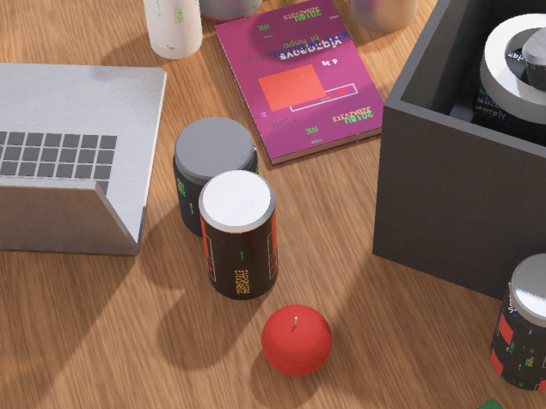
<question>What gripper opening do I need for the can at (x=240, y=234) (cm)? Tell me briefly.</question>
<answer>6.4 cm, roughly.</answer>
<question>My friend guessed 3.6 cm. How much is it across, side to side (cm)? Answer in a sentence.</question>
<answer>It measures about 6.4 cm.</answer>
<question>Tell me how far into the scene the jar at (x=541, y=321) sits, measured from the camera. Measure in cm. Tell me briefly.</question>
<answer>93.1 cm, roughly.</answer>
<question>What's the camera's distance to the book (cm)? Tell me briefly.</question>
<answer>Looks like 122.5 cm.</answer>
